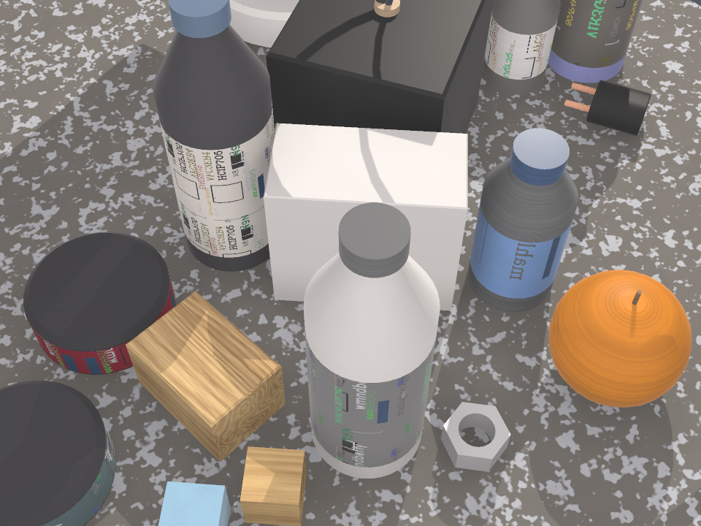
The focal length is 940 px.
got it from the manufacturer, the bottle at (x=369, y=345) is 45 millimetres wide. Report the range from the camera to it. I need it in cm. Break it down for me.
Actual size = 4.5 cm (as stated)
Edges: (305, 340), (435, 340)
Apparent size = 435 - 305 = 130 px
Depth = focal length * actual size / apparent size = 940 * 4.5 / 130 = 32.5 cm
